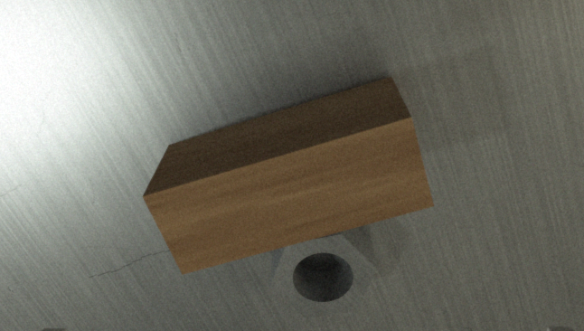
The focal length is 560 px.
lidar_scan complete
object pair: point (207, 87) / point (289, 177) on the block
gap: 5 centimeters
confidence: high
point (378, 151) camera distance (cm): 16.1
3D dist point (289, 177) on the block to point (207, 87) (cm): 5
